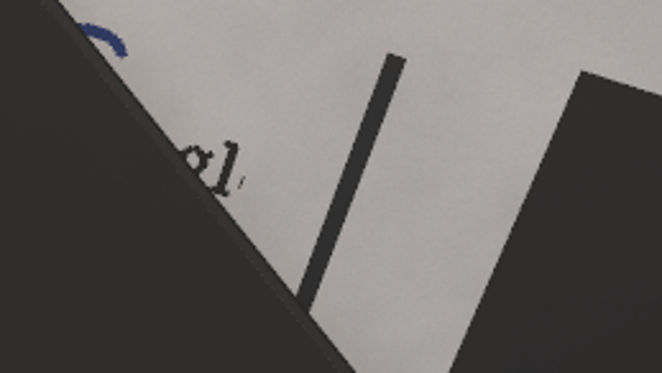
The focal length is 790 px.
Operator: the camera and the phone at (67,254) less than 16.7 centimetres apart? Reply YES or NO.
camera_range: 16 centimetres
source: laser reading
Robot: YES
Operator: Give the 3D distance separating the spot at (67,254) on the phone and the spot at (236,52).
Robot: 5.6 centimetres
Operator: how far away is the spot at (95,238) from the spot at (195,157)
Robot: 2.7 centimetres
